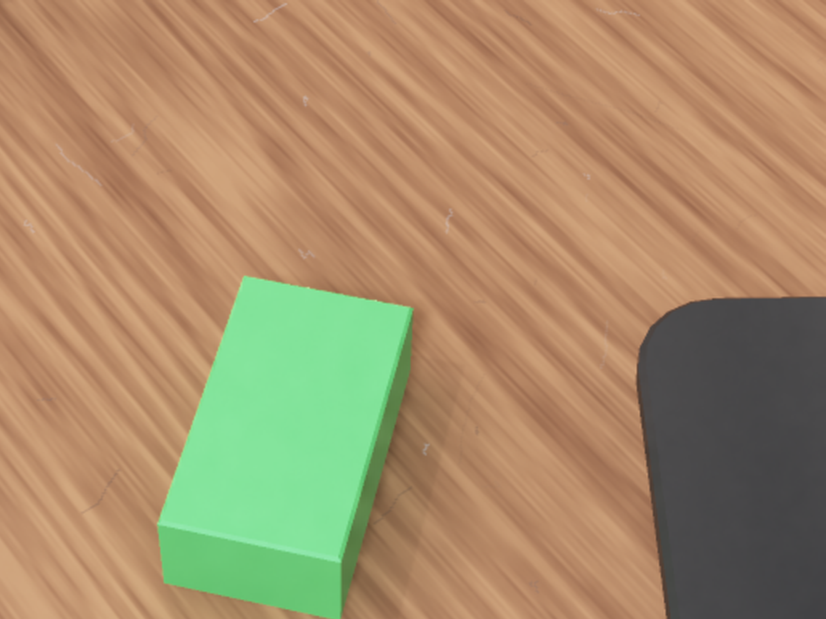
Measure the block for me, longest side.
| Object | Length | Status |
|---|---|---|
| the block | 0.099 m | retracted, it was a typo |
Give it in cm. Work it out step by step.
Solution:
Depth ≈ 58.8 cm
Edges: (241, 599), (327, 292)
Apparent size = √((327 - 241)² + (599 - 292)²) = 319 px
Focal length ≈ 2170 px
Real size = depth · apparent size / focal length = 58.8 · 319 / 2170 = 8.6 cm
